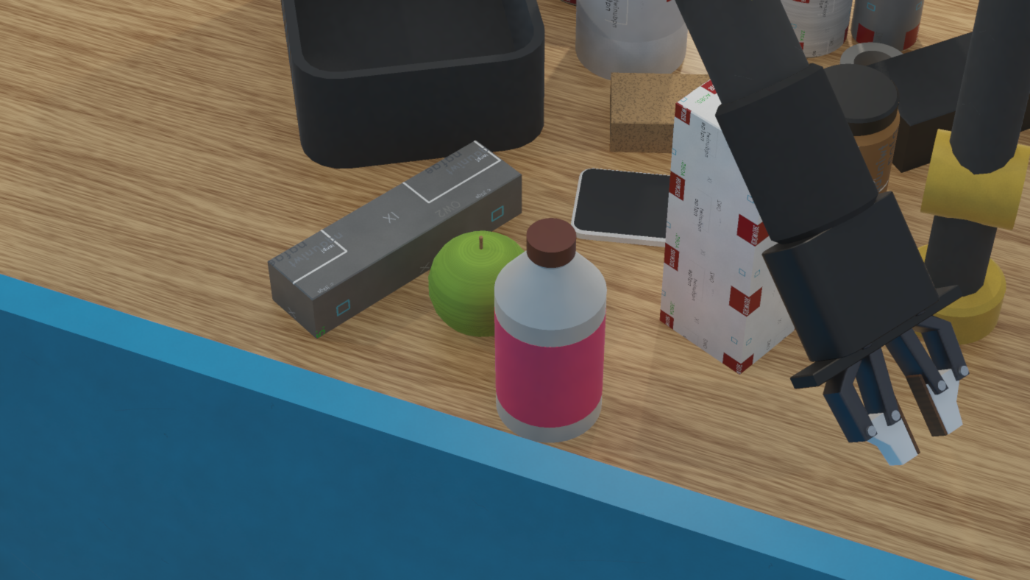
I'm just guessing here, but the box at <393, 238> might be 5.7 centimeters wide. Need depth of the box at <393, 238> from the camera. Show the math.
Actual size ≈ 6.1 cm
Endpoints: (374, 199), (419, 274)
Size in the image = sqrt((419 - 374)^2 + (274 - 199)^2) = 87 px
Focal length ≈ 1910 px
Depth = focal length * actual size / size in the image = 1910 * 6.1 / 87 = 133.9 cm
